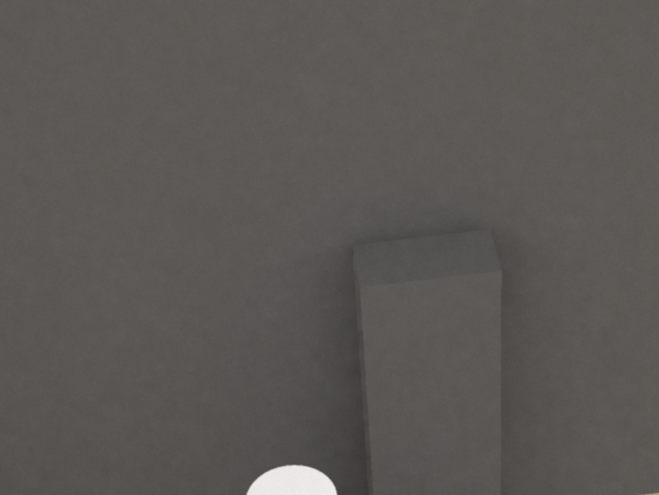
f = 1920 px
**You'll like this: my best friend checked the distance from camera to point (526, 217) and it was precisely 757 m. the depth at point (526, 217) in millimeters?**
I think there's been a mix-up: it looks like 757 mm, not 757 m.

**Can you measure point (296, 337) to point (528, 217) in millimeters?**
~108 mm

